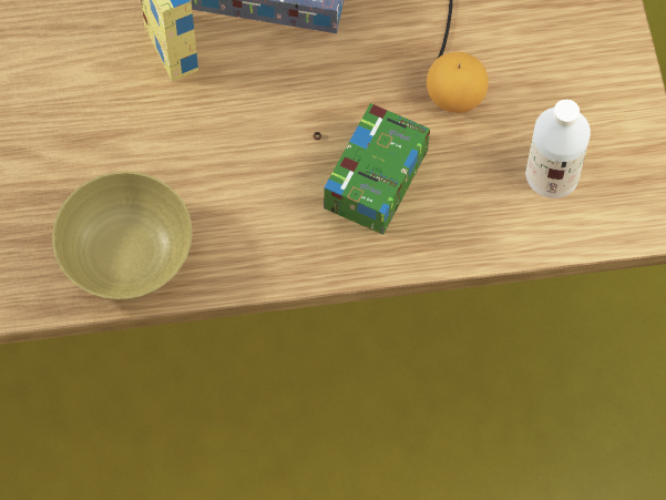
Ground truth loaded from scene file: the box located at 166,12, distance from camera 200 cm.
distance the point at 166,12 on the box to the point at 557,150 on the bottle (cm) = 41
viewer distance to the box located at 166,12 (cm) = 200
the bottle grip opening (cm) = 5
